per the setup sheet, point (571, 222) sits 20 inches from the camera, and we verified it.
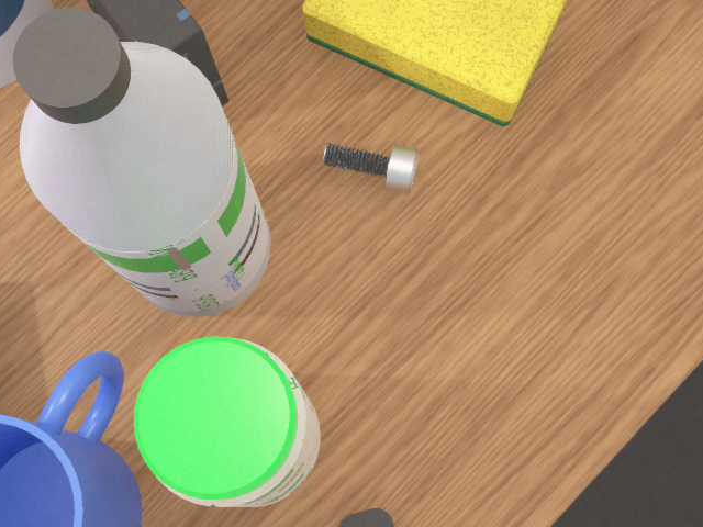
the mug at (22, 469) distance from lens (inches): 19.1
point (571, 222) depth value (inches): 20
